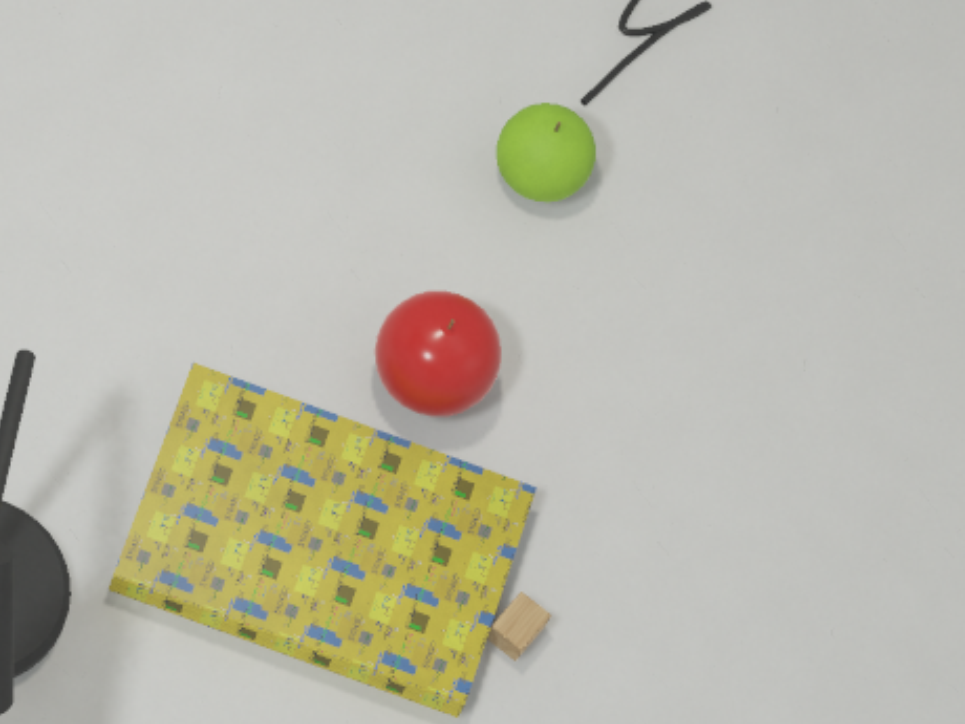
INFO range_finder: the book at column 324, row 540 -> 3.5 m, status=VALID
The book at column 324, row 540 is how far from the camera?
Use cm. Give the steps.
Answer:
Depth = 350.0 cm, as given
There's nothing to calculate: the depth is 350.0 cm.
